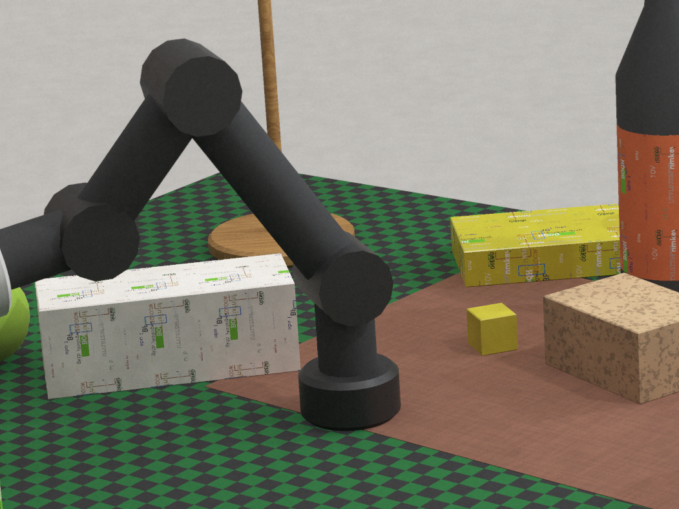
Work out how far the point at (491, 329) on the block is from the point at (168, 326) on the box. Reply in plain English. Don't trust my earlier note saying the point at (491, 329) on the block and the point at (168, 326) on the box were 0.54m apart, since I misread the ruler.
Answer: About 0.23m.
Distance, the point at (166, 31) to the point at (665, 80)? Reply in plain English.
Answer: Roughly 4.94m.
